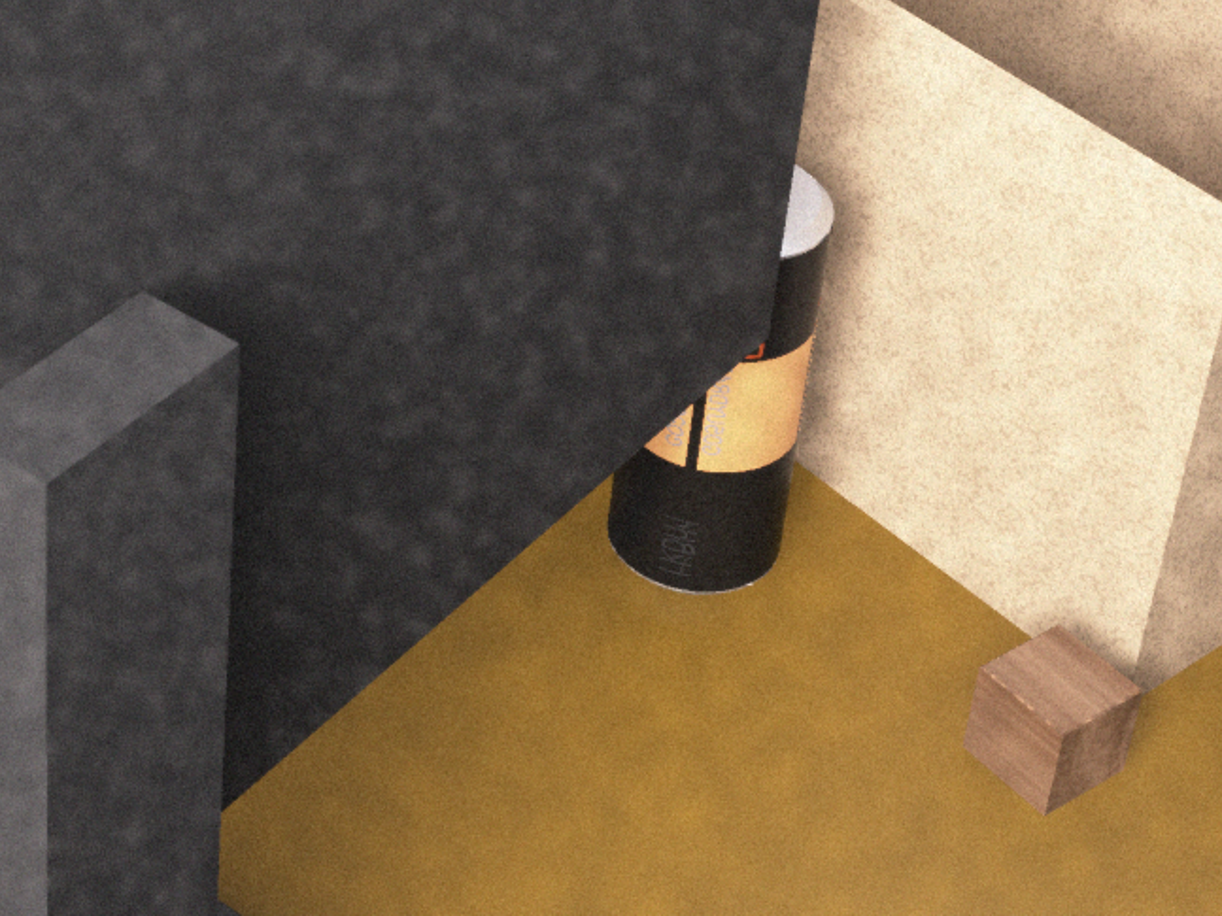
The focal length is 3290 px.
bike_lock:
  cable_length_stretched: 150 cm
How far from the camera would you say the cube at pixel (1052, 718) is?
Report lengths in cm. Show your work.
Real size: about 5.0 cm
Opposite edges: (986, 664), (1117, 773)
Size in pixels = sqrt((1117 - 986)^2 + (773 - 664)^2) = 170 px
Depth = focal length * real size / size in pixels = 3290 * 5.0 / 170 = 96.8 cm
